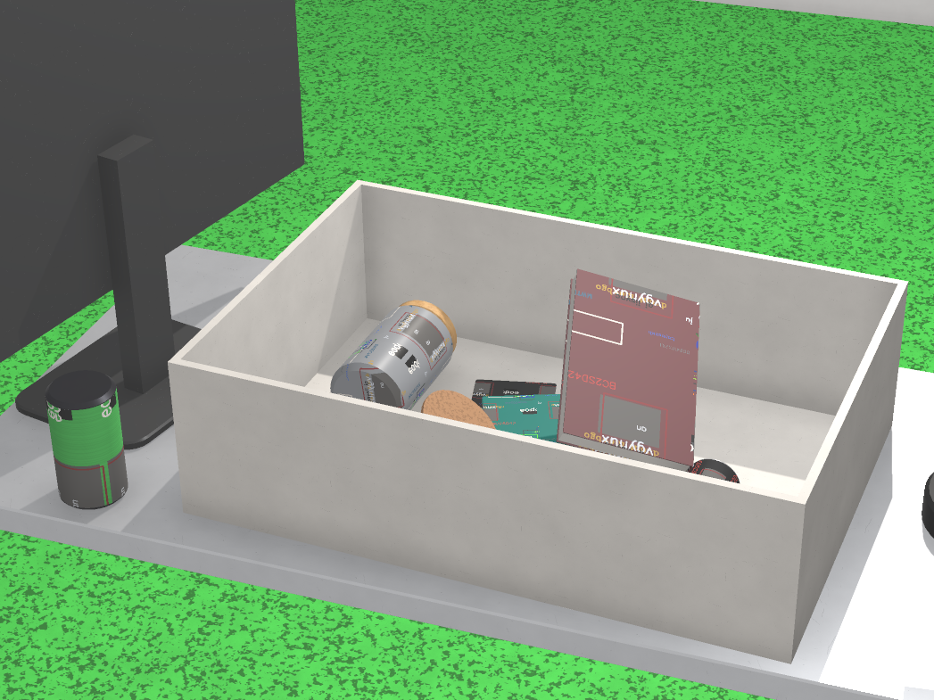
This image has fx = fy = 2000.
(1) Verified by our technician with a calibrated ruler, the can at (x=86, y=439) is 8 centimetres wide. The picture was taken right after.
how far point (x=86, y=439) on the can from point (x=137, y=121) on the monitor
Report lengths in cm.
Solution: Straight line: 41 centimetres.
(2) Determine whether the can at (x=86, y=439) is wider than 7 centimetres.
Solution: Yes
